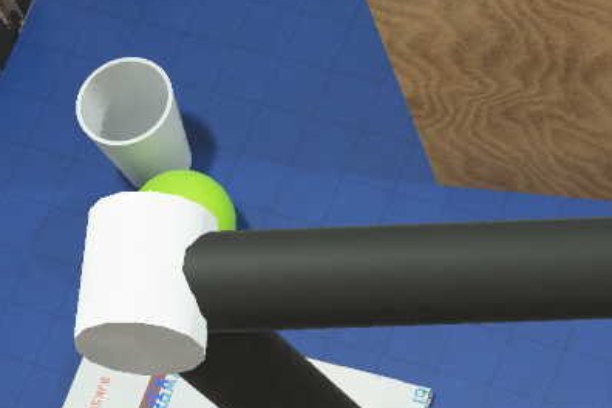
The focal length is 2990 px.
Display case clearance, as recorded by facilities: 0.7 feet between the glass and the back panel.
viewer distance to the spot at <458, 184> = 6.9 feet.
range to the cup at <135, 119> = 7.1 feet.
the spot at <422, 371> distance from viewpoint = 6.7 feet.
